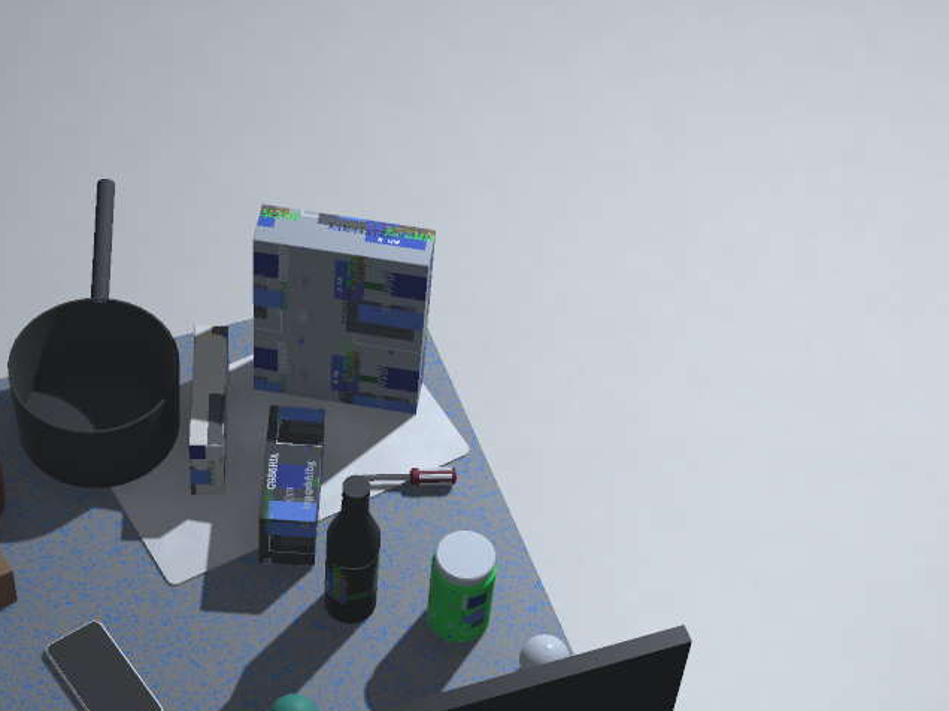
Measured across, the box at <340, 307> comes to 0.2 m.
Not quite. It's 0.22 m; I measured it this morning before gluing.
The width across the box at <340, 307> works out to 0.22 m.
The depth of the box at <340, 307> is 3.04 m.
